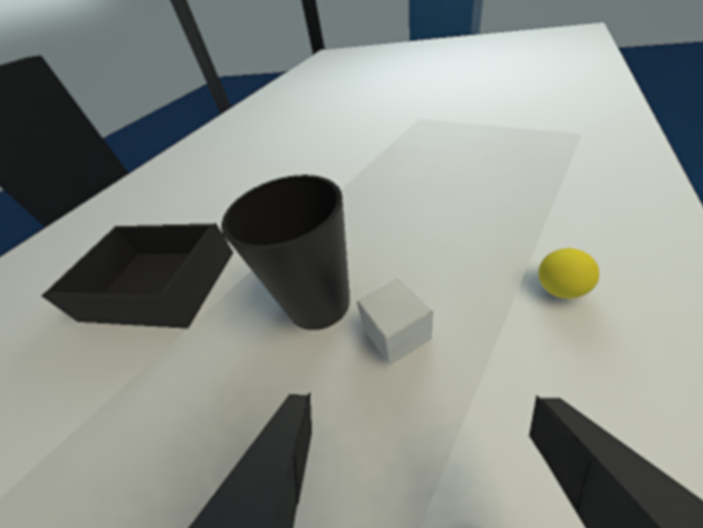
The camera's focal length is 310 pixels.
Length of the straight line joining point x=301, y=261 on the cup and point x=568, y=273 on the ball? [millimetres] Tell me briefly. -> About 166 millimetres.
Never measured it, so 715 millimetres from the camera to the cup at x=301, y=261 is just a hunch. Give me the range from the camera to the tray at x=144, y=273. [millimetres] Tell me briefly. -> Somewhere near 304 millimetres.
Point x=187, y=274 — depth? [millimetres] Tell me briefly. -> It's roughly 248 millimetres from the lens.
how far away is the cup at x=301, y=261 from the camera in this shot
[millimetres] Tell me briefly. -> Approximately 168 millimetres.
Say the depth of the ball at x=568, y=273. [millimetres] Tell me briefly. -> Approximately 194 millimetres.
